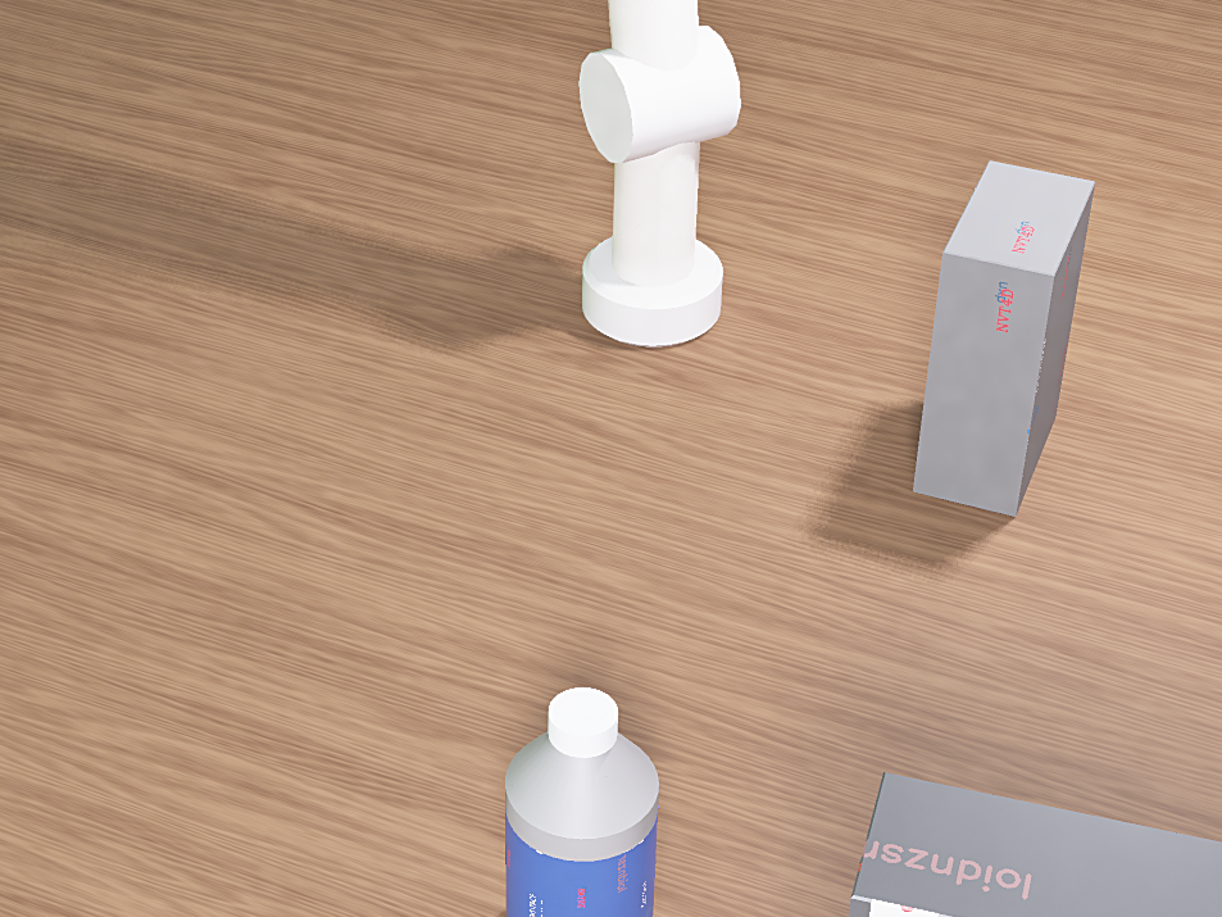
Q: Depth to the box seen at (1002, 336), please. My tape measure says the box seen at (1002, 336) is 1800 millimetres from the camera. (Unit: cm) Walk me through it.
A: Distance from the camera ≈ 180.0 cm (your figure)
So the depth is 180.0 cm.
